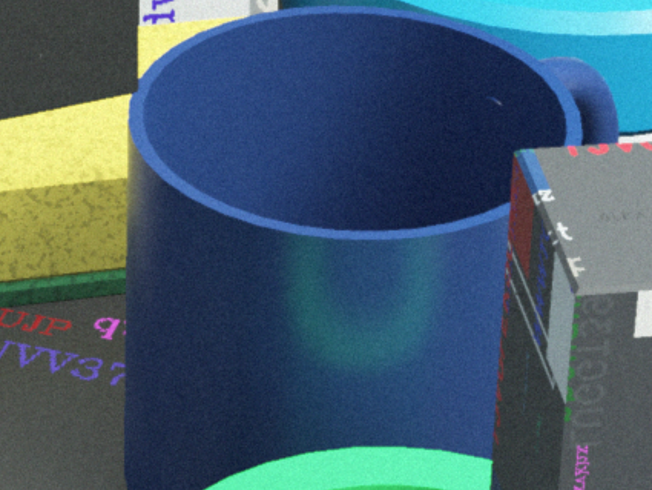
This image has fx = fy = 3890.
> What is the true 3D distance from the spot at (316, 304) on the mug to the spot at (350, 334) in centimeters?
0.9 cm
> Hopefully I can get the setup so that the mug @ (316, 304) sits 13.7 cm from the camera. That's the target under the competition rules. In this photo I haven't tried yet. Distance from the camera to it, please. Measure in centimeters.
74.8 cm
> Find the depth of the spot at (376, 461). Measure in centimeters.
74.5 cm
